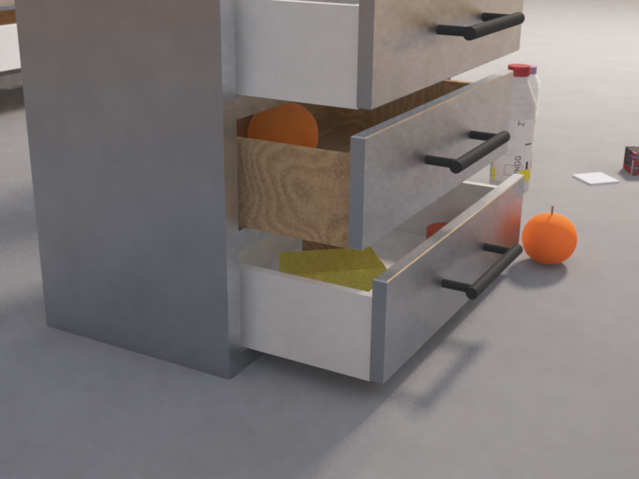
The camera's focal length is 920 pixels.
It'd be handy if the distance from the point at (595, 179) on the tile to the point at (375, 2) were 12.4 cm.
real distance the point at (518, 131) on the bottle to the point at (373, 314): 61.6 cm.
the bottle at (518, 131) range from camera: 124 cm.
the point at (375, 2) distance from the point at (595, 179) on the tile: 79 cm.
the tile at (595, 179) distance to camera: 132.8 cm.
